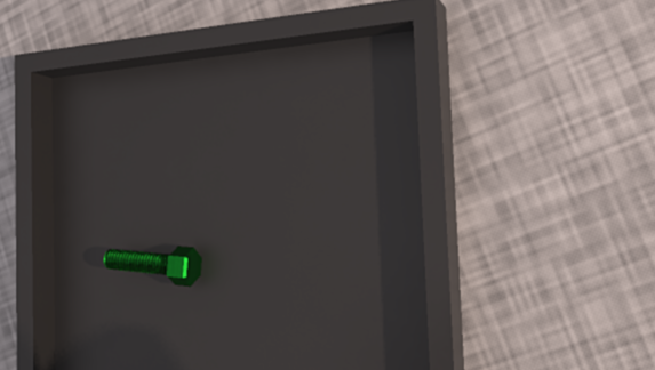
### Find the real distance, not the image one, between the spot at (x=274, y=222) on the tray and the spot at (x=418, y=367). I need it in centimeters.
5.3 cm

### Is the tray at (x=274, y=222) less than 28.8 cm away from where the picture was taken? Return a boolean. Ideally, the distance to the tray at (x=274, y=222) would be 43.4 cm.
true

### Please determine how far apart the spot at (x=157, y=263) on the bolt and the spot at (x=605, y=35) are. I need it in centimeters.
12.8 cm

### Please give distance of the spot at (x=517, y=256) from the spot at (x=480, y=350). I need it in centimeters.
2.5 cm

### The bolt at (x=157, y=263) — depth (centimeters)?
22.5 cm

